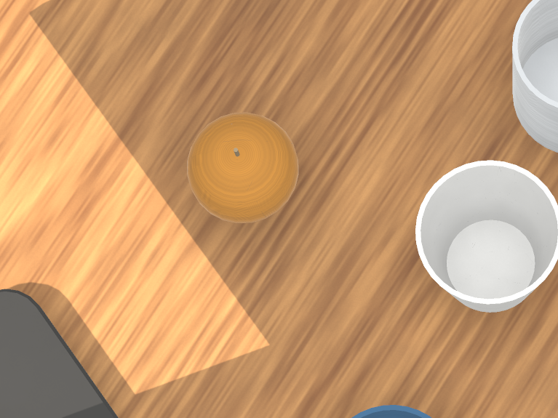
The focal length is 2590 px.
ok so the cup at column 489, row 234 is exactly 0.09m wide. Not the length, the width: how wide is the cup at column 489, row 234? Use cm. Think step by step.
Physical span ≈ 9.0 cm (given)
Answer: 9.0 cm
